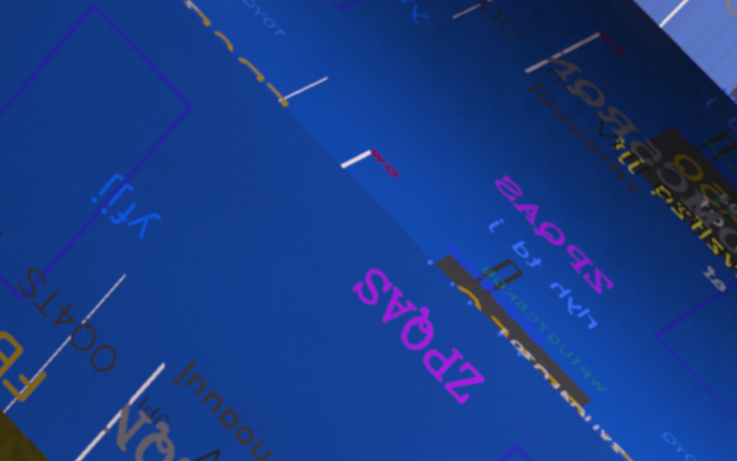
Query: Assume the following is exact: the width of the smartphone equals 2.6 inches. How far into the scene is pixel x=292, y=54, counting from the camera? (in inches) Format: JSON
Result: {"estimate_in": 28}
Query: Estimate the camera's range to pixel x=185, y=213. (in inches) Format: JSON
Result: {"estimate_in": 27.9}
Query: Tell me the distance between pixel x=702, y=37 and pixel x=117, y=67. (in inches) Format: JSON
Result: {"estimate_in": 2.9}
